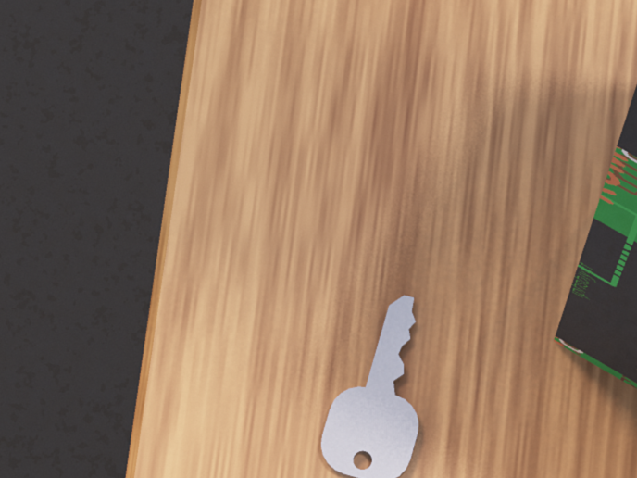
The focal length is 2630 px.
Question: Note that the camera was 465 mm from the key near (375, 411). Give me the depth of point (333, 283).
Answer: 474 mm.

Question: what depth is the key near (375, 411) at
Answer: 465 mm.

